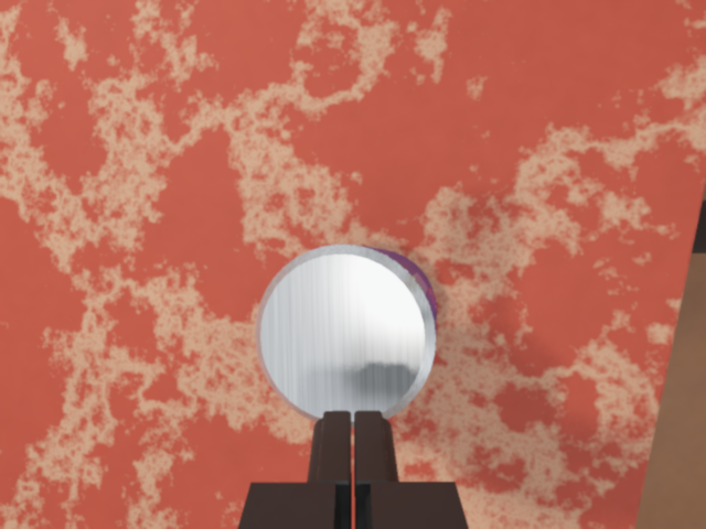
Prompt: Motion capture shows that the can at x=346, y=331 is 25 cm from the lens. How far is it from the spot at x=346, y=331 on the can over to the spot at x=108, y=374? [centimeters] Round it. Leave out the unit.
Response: 32

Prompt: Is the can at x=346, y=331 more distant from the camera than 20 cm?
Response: yes

